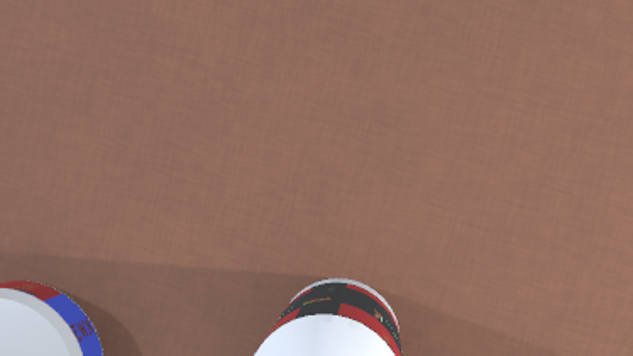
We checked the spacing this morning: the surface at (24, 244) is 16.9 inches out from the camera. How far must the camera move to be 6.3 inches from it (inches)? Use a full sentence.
That would be 10.6 inches.
